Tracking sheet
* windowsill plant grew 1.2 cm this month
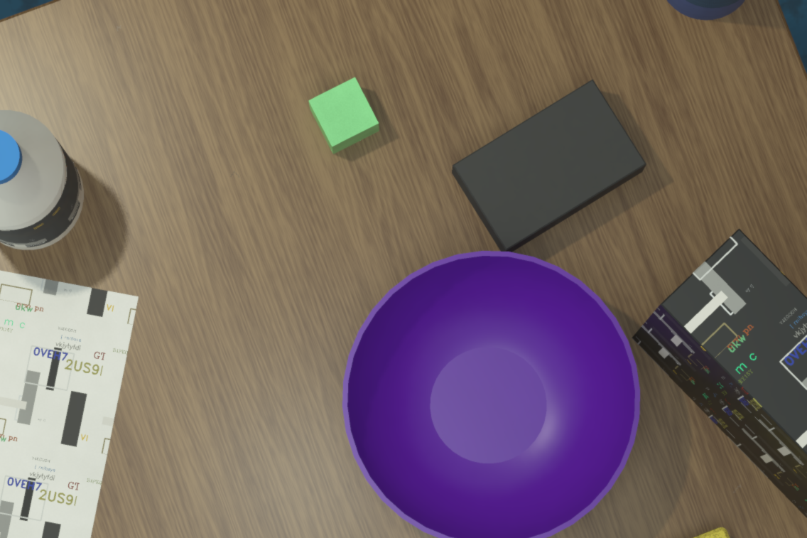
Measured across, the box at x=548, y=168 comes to 6 cm.
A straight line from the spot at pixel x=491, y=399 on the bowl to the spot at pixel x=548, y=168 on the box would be 15 cm long.
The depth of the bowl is 193 cm.
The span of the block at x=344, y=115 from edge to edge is 3 cm.
